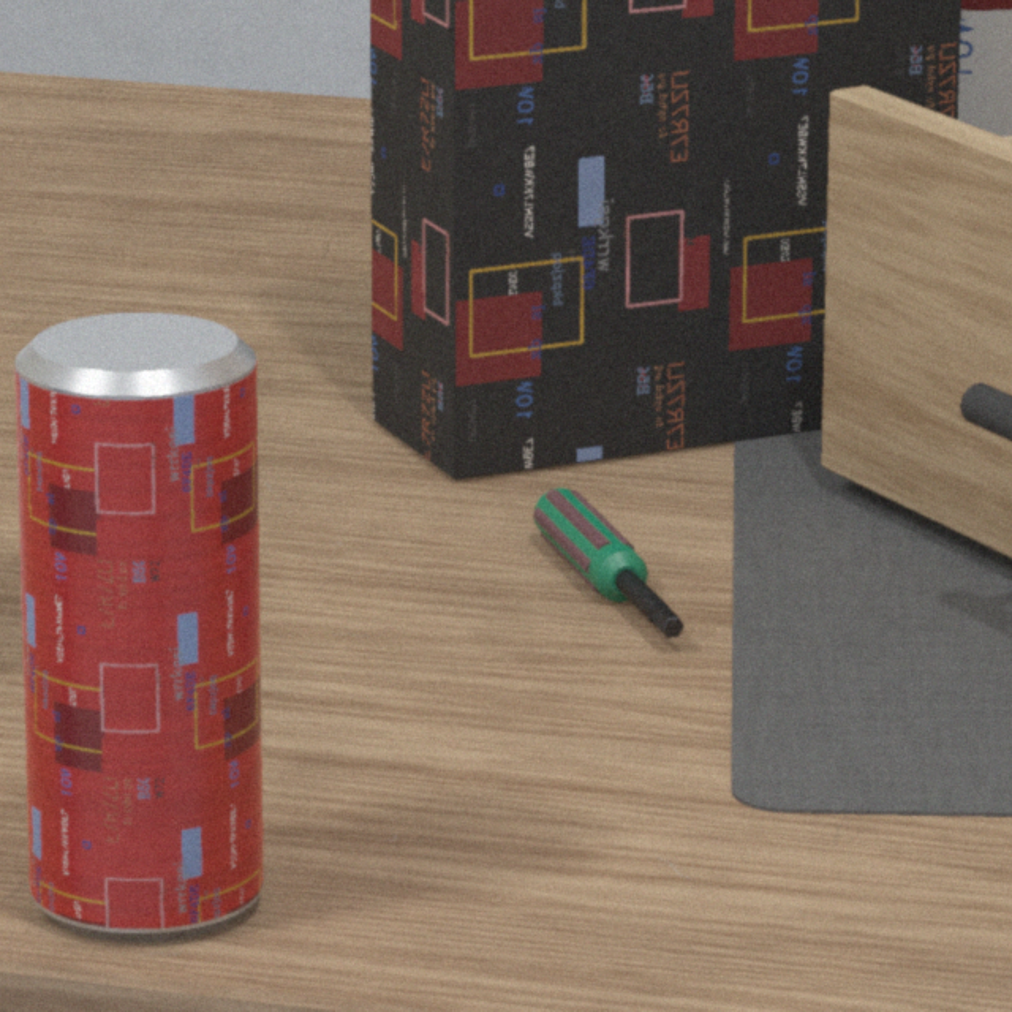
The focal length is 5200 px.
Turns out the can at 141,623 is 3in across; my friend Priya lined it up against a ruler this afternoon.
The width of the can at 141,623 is 3in.
